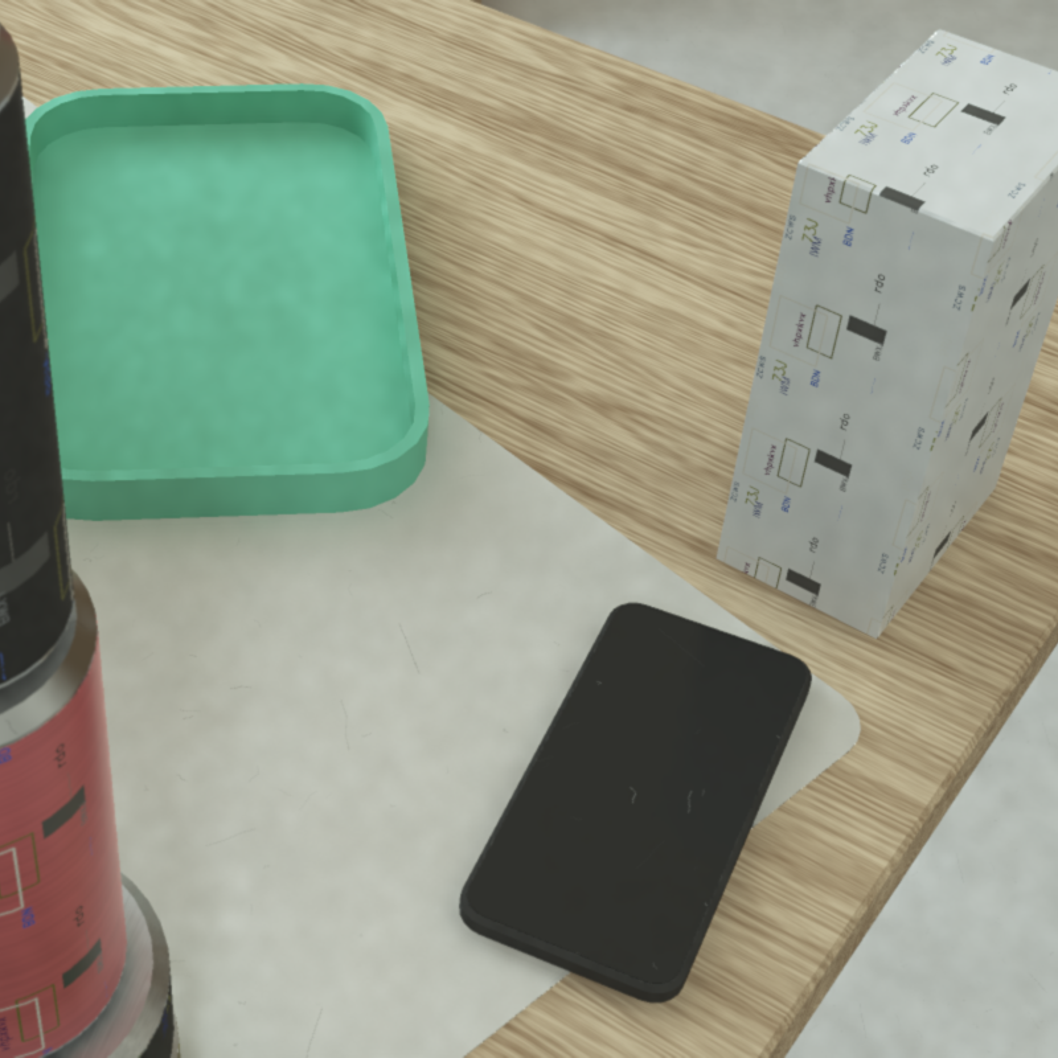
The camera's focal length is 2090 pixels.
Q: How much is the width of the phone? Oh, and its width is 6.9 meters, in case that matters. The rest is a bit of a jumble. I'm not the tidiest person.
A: 6.9 meters can't be right. It looks like about 0.068 meters.
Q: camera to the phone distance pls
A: 0.629 meters
